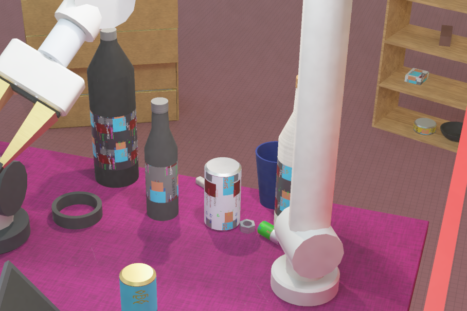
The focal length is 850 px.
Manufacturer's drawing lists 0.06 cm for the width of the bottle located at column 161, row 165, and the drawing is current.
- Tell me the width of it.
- About 0.06 m, going by the photo. Is 0.06 cm a typo?
